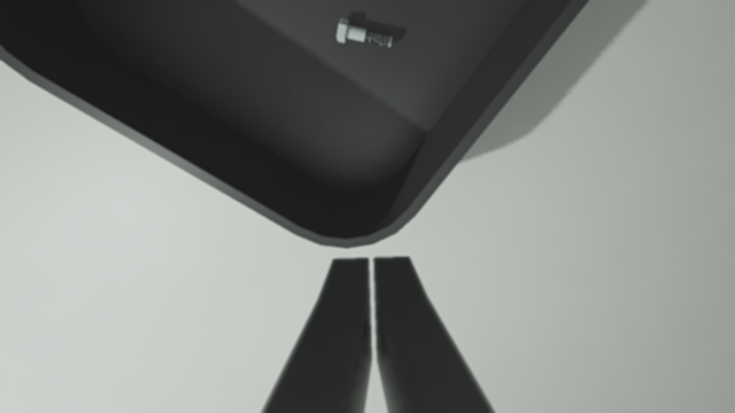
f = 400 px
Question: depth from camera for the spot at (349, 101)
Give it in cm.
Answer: Estimated at 21.8 cm.

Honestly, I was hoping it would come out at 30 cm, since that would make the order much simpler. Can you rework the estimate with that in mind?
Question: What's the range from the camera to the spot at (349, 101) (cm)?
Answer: Depth: 21.8 cm.

